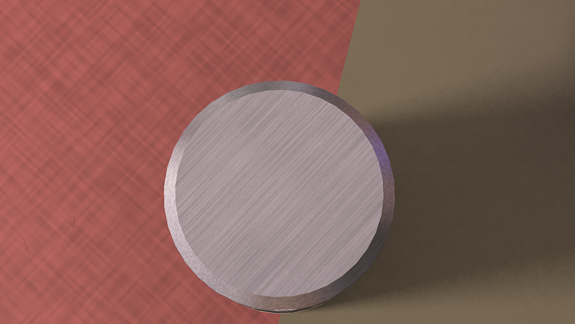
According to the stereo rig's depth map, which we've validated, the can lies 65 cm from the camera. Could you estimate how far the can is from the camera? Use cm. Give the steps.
Distance ~ 65.0 cm (given)
So the depth is 65.0 cm.
